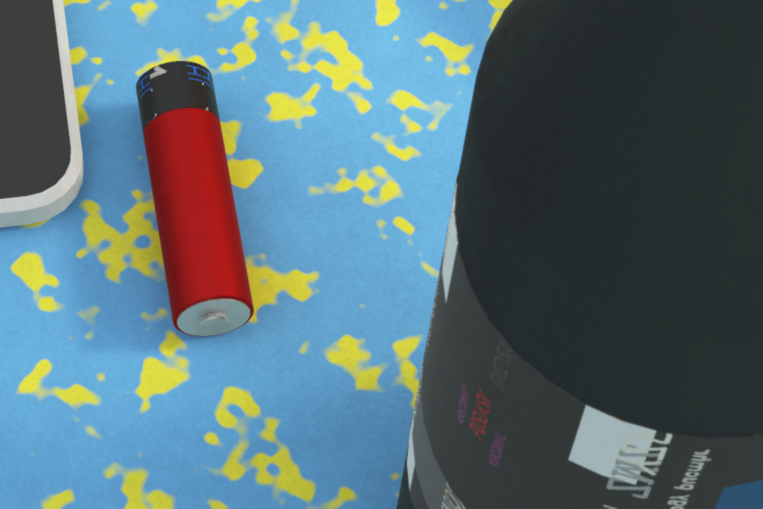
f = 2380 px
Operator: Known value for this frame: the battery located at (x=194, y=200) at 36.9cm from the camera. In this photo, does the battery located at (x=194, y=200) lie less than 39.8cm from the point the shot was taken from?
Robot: Yes.
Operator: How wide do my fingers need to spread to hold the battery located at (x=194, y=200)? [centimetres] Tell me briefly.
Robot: 1.2cm
